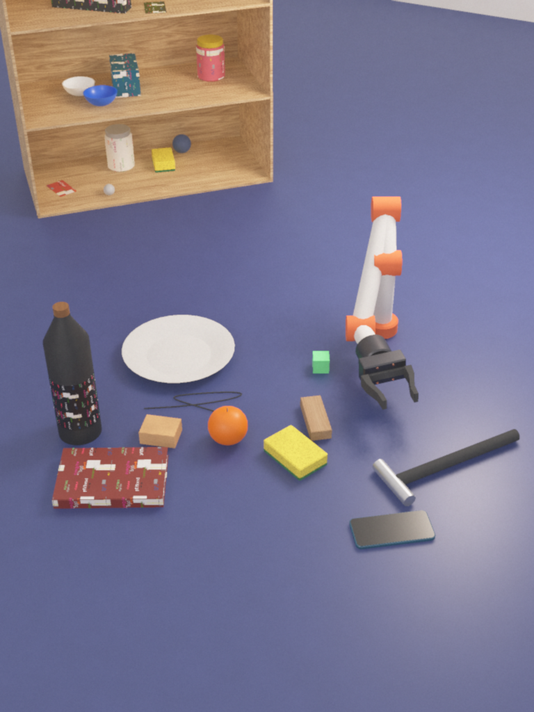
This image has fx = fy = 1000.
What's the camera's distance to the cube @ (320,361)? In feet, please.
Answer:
Looks like 7.1 ft.
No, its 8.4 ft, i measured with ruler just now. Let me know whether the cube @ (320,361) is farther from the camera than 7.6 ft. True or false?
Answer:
true
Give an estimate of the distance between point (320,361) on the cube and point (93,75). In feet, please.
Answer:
Straight line: 4.8 ft.
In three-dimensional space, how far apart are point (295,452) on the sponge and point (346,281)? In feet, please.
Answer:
I get 2.6 ft.
